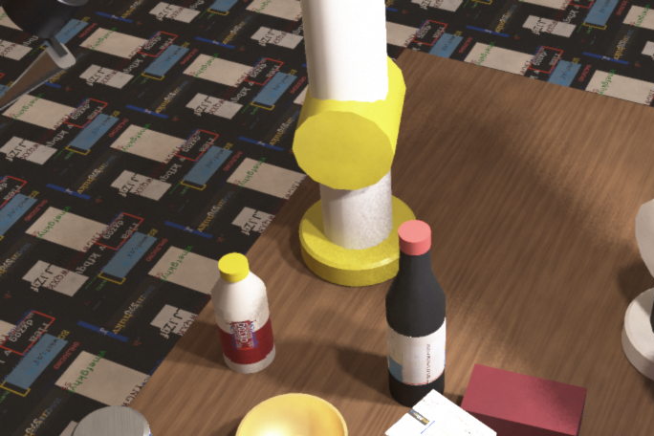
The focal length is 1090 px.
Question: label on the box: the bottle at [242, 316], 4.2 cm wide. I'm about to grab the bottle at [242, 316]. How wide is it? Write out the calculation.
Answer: Real size: about 4.2 cm (your figure)
There's nothing to calculate: the width is 4.2 cm.
